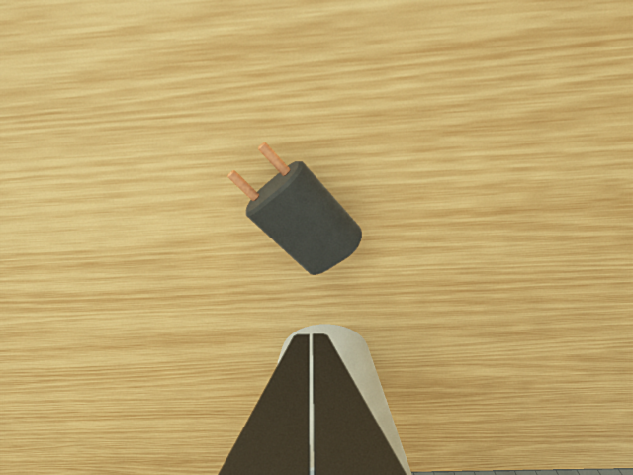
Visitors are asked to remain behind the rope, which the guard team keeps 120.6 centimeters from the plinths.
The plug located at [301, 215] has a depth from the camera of 13 centimeters.
